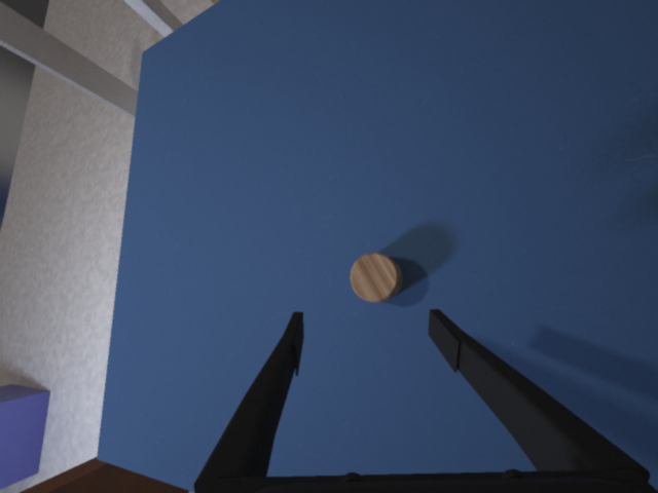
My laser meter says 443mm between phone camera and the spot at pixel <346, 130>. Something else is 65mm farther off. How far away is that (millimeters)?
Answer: 508mm
